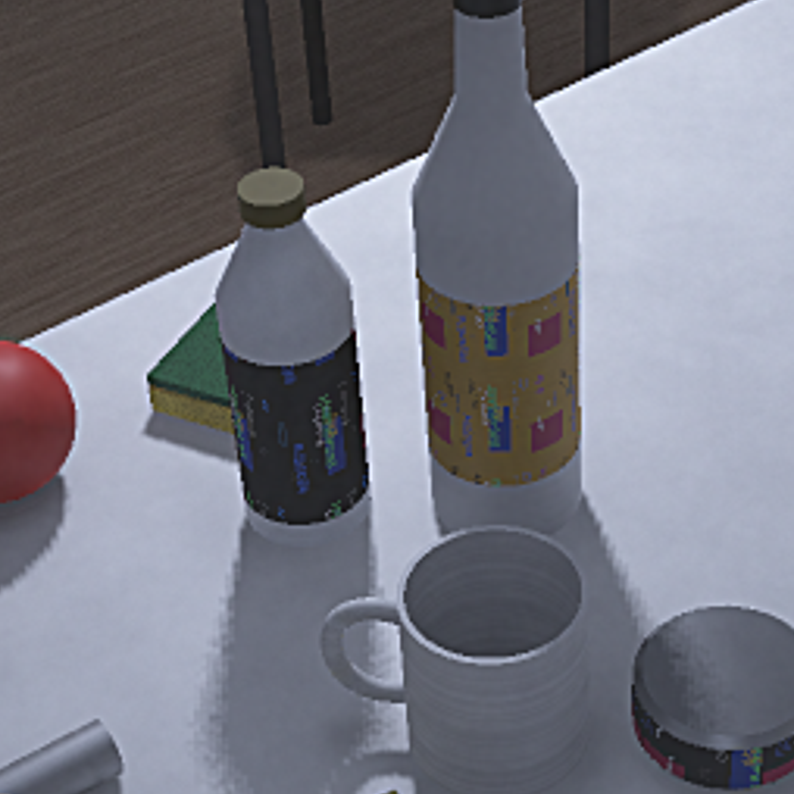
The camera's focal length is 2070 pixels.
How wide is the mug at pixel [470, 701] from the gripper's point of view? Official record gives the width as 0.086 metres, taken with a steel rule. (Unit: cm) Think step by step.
True size ~ 8.6 cm (your figure)
So the width is 8.6 cm.
